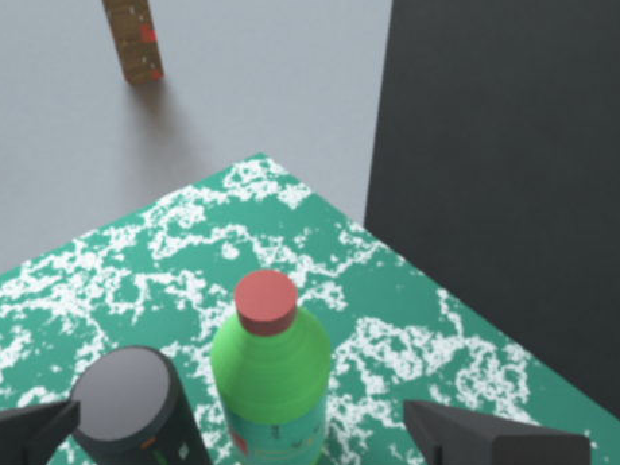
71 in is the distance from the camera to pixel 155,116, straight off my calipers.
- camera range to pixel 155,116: 71 in
